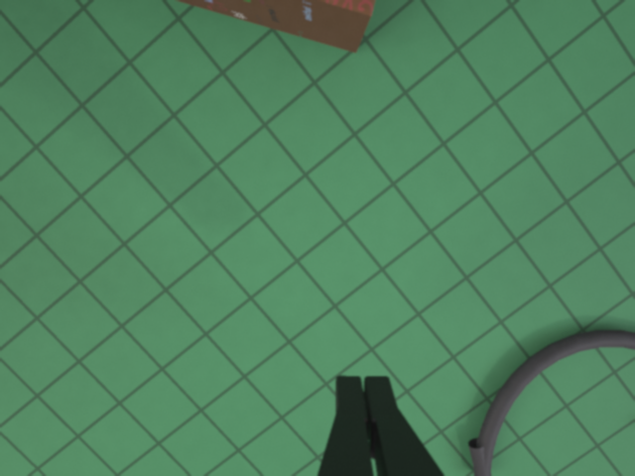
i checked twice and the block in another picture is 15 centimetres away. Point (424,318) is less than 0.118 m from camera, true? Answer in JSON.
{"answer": false}
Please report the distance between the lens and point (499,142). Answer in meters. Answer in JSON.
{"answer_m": 0.153}
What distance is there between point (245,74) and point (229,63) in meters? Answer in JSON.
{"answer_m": 0.006}
